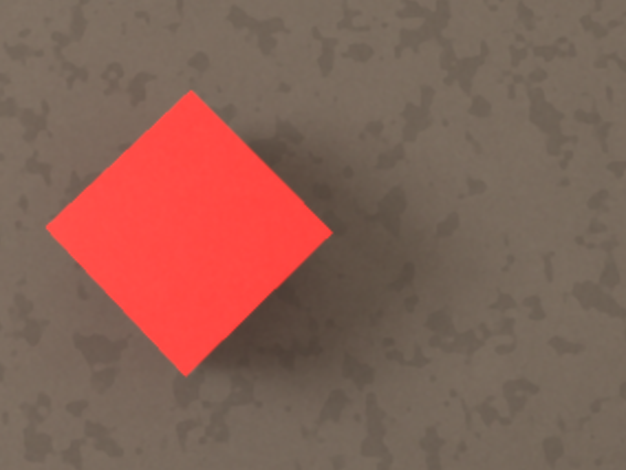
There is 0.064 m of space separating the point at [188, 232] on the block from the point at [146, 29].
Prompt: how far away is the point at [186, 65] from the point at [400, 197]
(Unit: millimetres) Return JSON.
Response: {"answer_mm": 57}

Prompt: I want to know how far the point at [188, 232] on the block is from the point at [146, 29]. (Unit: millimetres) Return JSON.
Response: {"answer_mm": 64}

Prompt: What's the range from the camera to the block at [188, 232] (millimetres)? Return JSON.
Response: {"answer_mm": 171}

